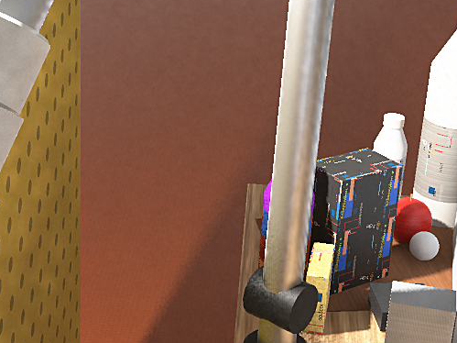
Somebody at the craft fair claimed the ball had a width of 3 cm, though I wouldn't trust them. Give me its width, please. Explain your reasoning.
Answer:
Depth ≈ 142.4 cm
Edges: (409, 245), (438, 245)
Apparent size = 438 − 409 = 29 px
Focal length ≈ 1050 px
True size = depth × apparent size / focal length = 142.4 × 29 / 1050 = 3.9 cm
